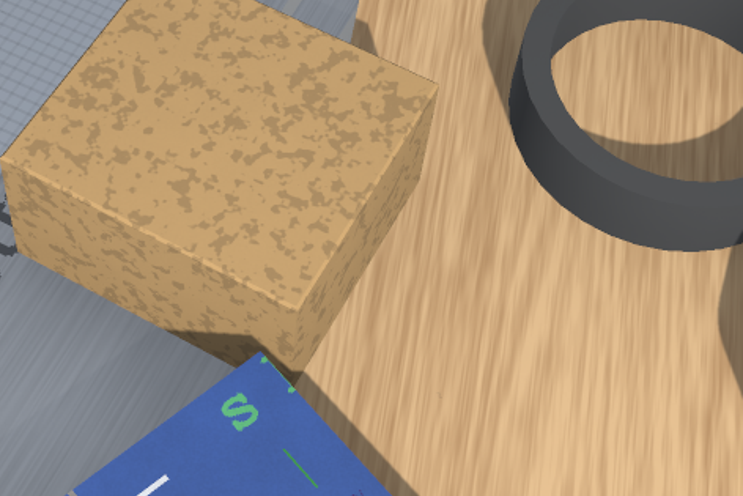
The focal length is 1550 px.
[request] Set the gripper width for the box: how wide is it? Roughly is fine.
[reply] 0.1 meters
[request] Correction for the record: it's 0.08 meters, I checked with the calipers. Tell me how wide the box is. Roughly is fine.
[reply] 0.08 meters
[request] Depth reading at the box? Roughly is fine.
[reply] 0.32 meters
